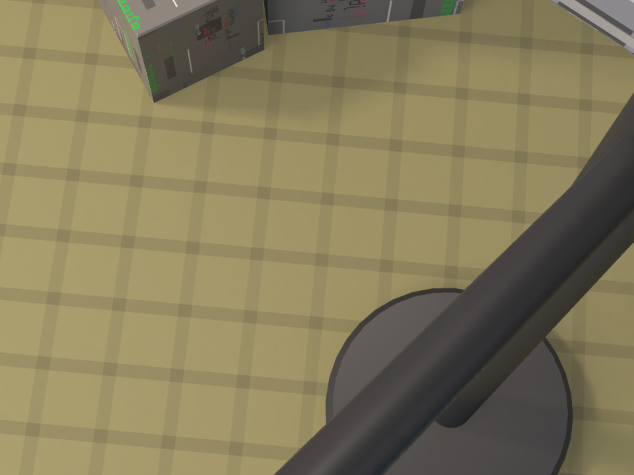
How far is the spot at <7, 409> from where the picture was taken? 56.9 centimeters.
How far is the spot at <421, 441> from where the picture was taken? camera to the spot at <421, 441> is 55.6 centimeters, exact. 55.6 centimeters.
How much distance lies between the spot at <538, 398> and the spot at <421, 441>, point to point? 5.7 centimeters.
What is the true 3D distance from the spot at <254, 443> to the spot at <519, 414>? 12.1 centimeters.
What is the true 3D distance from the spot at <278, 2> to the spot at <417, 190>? 11.3 centimeters.
